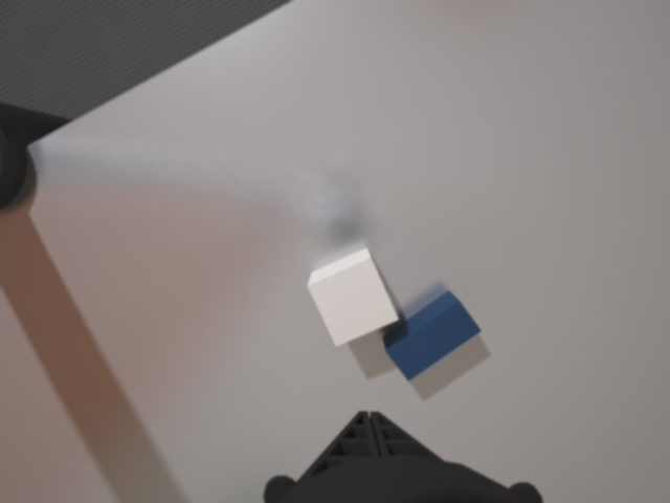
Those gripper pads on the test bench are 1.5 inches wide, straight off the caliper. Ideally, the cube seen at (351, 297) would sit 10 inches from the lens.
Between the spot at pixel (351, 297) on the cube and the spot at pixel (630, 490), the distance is 11.6 inches.
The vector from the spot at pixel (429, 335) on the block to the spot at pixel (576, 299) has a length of 4.9 inches.
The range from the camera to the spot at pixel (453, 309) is 12.2 inches.
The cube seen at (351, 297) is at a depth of 11.6 inches.
